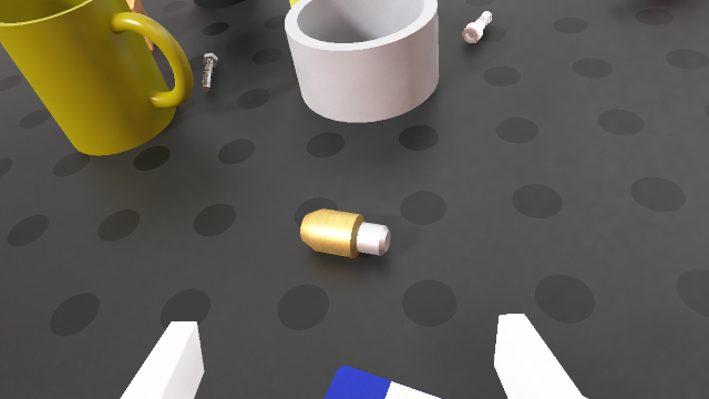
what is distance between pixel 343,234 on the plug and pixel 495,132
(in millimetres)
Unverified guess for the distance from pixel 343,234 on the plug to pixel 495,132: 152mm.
about 114mm
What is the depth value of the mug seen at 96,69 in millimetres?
about 274mm
